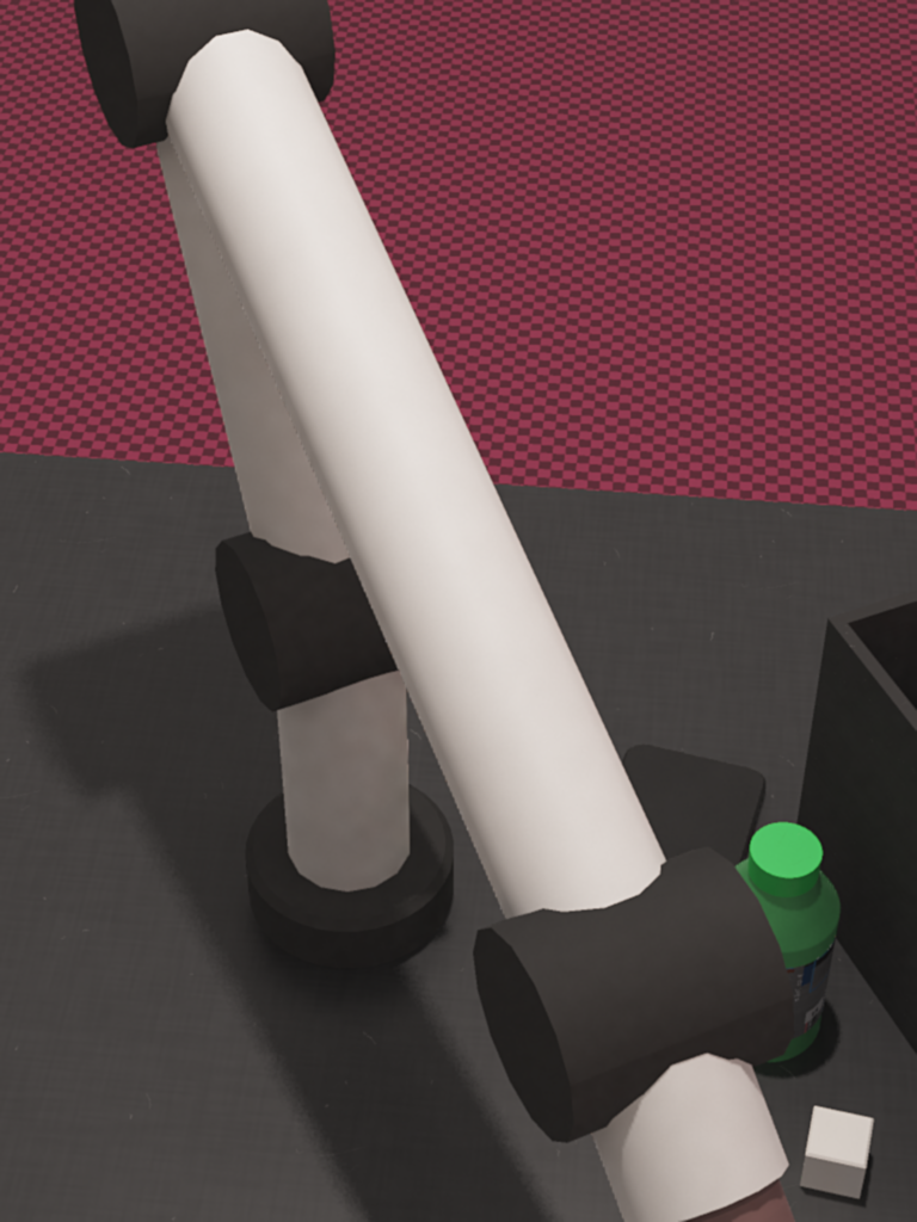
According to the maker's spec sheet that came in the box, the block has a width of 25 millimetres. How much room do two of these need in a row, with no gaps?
50 millimetres
